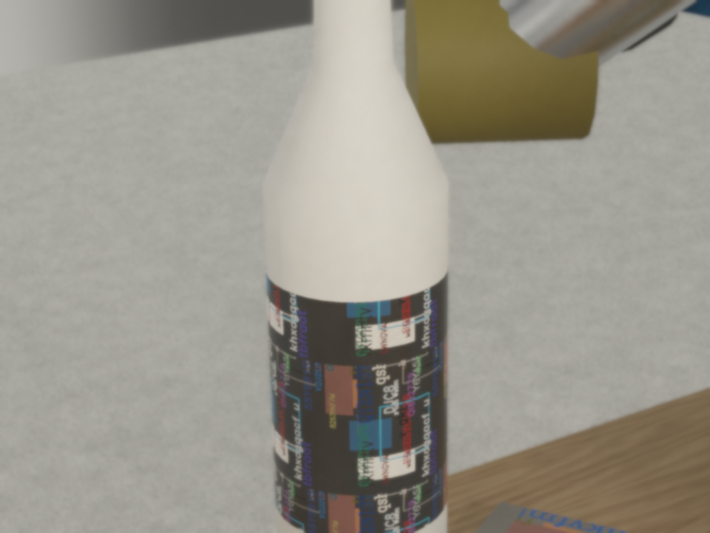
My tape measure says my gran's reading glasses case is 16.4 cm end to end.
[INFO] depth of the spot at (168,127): 432.8 cm
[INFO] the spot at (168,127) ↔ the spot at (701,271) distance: 163.6 cm
